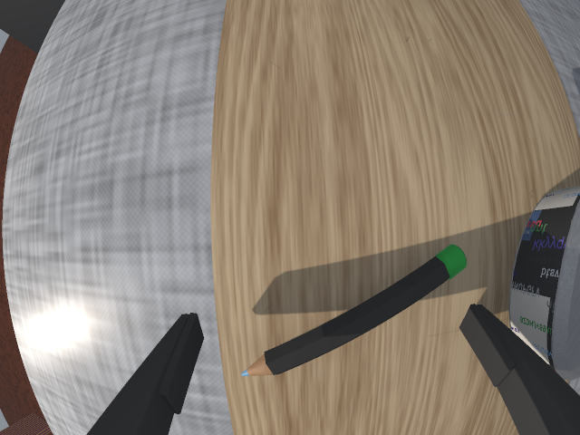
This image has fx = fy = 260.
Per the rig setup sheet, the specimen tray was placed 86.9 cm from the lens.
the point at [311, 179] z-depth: 8.8 cm
